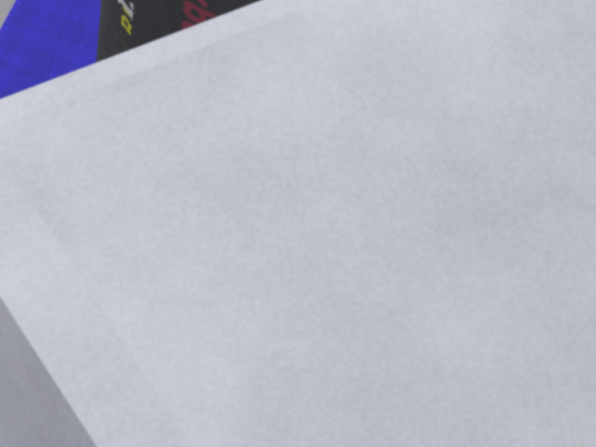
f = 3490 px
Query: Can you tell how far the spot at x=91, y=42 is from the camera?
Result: 73.2 centimetres
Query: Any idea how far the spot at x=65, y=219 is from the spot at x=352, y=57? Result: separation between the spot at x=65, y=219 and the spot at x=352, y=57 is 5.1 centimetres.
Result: 5.1 centimetres
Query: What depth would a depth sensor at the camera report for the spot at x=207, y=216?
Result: 47.9 centimetres
